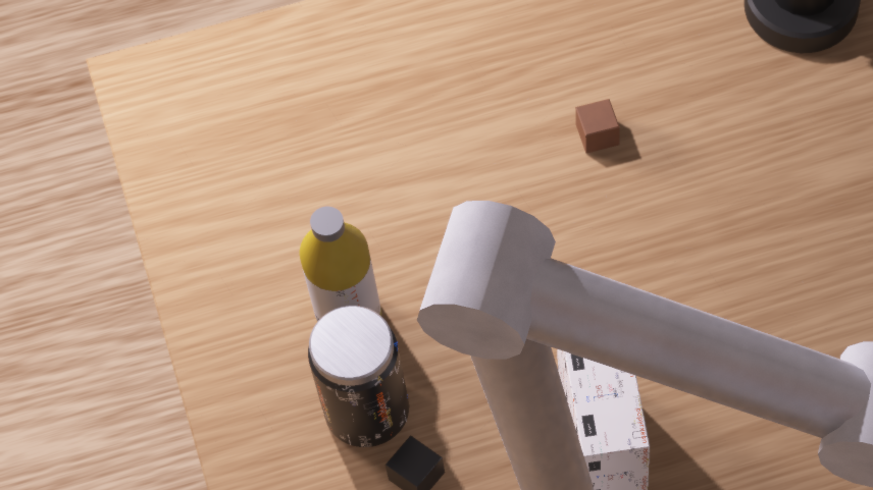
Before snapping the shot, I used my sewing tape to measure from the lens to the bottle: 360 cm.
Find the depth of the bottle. 360 cm
